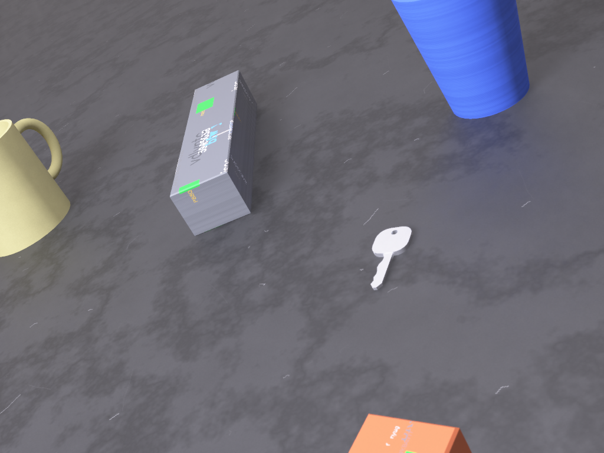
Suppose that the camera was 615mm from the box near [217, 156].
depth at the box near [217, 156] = 615mm
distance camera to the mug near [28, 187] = 736mm
